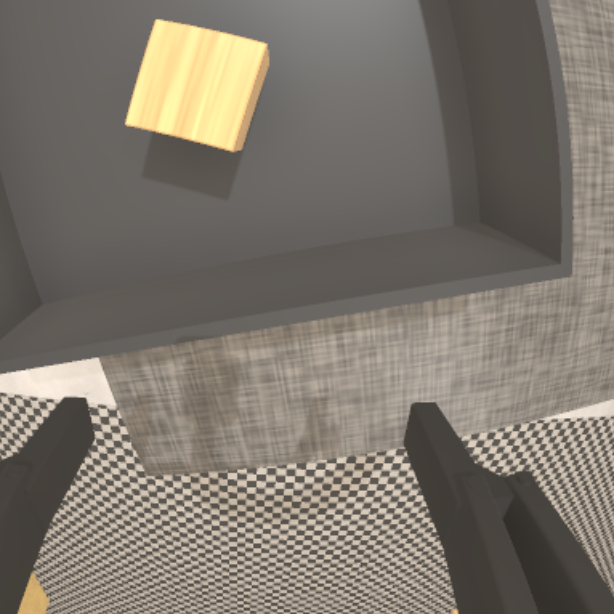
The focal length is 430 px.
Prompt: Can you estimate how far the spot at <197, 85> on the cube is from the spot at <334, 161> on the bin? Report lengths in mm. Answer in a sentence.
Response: In the real scene, the spot at <334, 161> on the bin and the spot at <197, 85> on the cube are separated by 90 millimeters, point to point.

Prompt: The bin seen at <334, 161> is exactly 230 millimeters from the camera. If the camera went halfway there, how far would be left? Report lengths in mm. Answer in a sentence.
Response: That would be 115 millimeters.

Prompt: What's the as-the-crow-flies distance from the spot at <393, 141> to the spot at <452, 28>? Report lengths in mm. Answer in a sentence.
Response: The spot at <393, 141> and the spot at <452, 28> are 80 millimeters apart.

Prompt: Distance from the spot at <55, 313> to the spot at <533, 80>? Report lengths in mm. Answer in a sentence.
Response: Going straight from the spot at <533, 80> to the spot at <55, 313> covers 272 millimeters.

